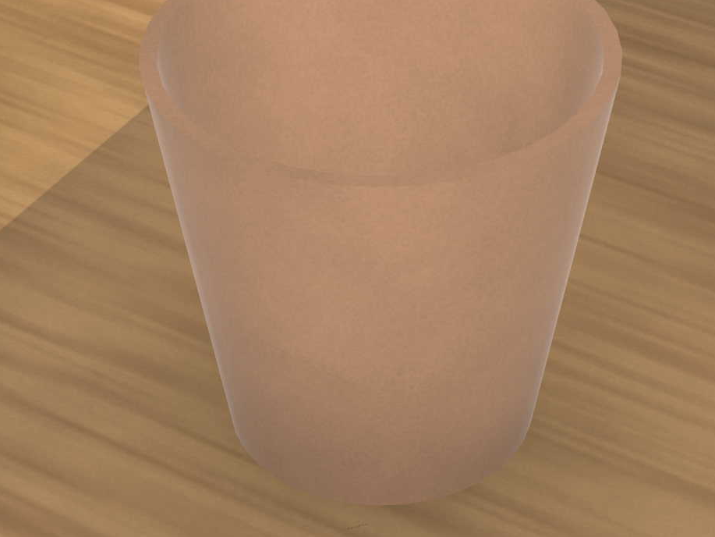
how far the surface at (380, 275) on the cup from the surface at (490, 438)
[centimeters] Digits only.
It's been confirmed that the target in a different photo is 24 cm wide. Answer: 5
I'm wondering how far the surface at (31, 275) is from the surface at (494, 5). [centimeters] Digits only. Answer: 11
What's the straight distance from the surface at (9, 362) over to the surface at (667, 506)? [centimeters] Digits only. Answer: 13
